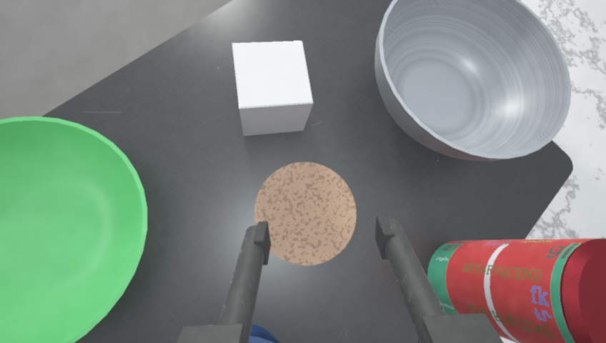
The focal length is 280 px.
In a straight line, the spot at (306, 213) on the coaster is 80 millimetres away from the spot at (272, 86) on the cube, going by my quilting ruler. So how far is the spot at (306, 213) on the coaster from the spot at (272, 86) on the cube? 80 millimetres
